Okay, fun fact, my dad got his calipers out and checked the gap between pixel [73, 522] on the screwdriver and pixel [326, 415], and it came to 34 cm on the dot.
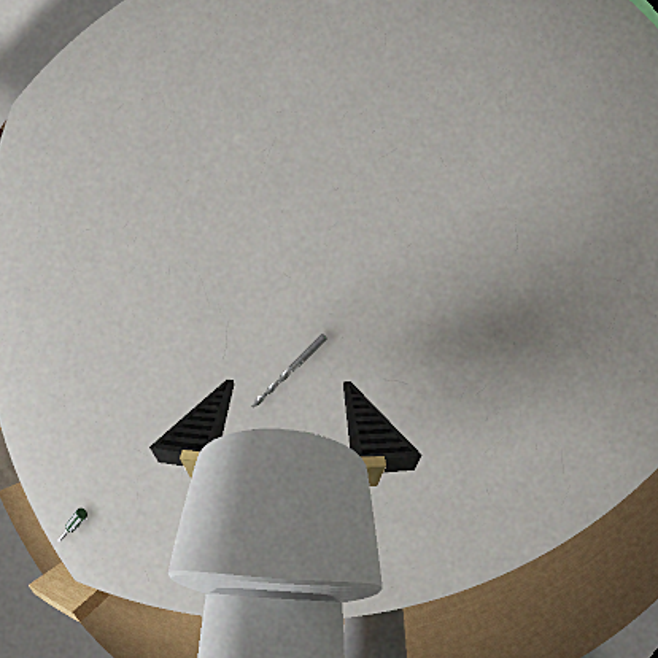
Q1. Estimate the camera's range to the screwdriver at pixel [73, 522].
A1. It's 19.8 cm away.

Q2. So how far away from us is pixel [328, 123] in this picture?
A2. 18.3 cm from the camera.

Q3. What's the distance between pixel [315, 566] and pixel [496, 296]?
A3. It comes to 18.1 cm.

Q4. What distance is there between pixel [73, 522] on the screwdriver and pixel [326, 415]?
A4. Based on your figure, 34 cm.

